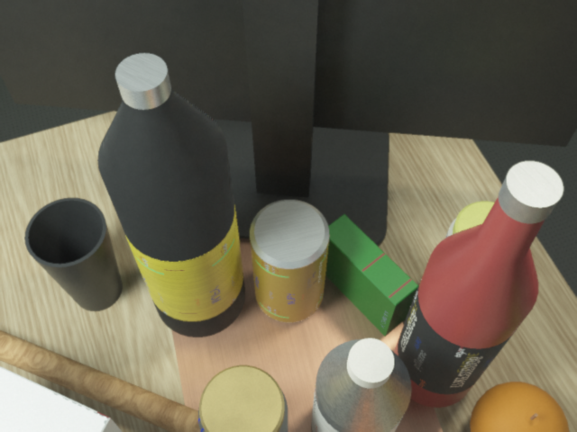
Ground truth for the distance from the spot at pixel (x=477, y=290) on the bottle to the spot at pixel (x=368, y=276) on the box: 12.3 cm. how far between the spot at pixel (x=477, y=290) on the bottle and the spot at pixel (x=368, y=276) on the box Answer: I get 12.3 cm.
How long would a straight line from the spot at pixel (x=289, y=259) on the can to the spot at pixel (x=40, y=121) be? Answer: Straight line: 87.4 cm.
